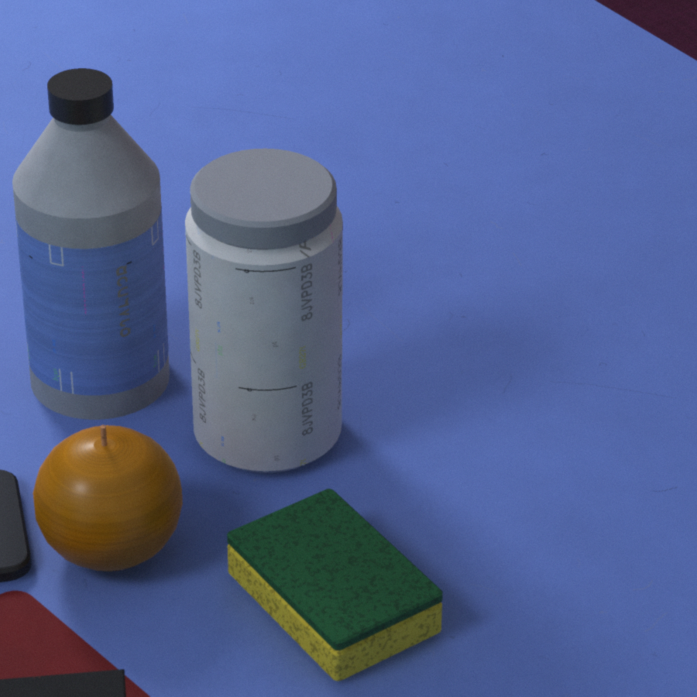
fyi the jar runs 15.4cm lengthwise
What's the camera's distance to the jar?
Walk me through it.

Physical size ~ 15.4 cm (from the question)
Edge pixels: (264, 149), (264, 472)
Size in pixels = 472 - 149 = 323 px
Focal length ~ 2340 px
Distance from the camera = focal length * physical size / size in pixels = 2340 * 15.4 / 323 = 111.6 cm
